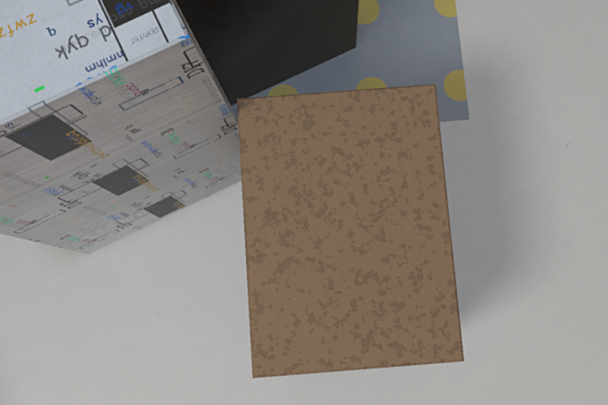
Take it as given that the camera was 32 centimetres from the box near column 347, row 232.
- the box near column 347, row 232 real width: 10 centimetres
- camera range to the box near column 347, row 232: 32 centimetres
